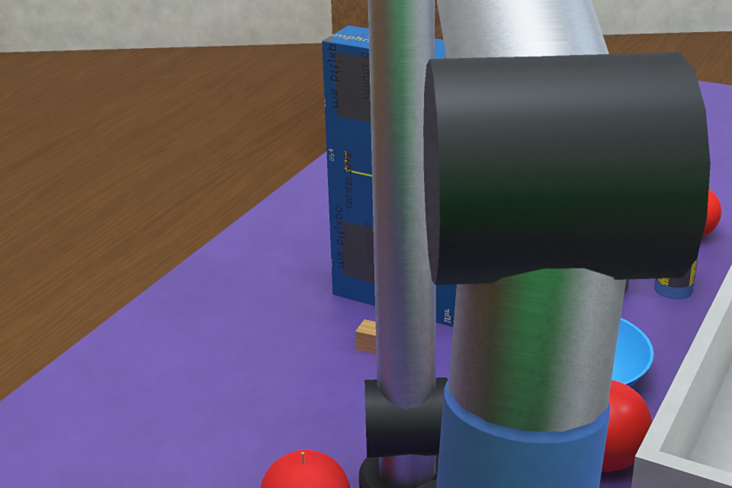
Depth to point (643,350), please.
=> 1076 mm.
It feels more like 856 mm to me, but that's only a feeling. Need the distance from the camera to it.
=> 1076 mm.
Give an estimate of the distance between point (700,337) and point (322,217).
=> 588 mm.
